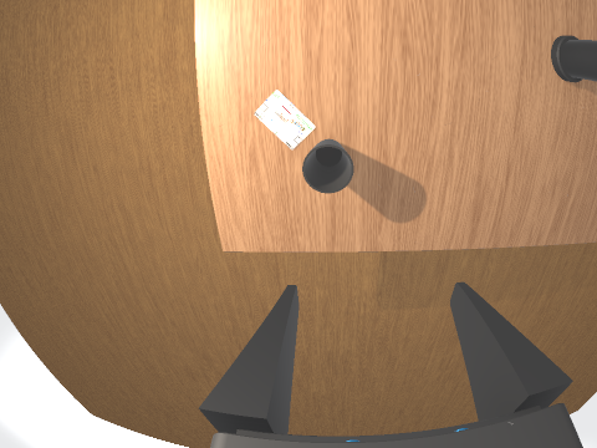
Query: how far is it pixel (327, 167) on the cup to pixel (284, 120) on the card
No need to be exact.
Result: 10 centimeters
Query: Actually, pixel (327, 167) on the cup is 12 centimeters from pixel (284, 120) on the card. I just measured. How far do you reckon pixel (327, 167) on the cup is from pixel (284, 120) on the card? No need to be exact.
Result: 12 centimeters
